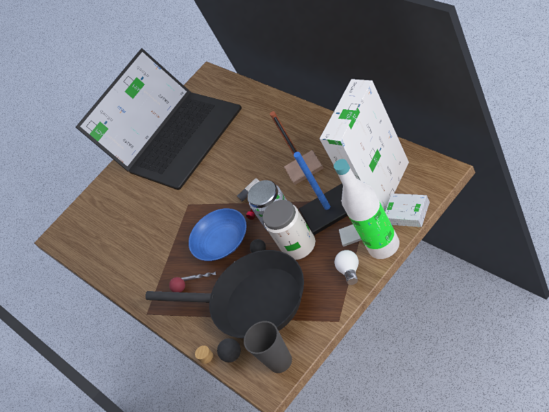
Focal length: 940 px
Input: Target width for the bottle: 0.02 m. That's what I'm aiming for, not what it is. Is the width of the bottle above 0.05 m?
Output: Yes
